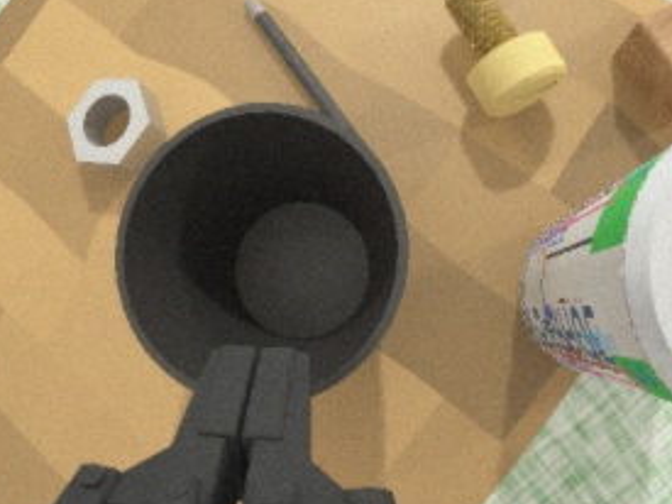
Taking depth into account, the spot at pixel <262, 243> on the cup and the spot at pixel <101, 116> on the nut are 10 centimetres apart.
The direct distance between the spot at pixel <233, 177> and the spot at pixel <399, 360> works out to 10 centimetres.
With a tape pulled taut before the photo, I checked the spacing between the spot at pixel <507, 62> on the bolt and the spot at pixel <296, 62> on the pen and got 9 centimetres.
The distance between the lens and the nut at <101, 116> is 24 centimetres.
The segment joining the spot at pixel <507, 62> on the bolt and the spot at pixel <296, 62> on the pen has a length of 9 centimetres.
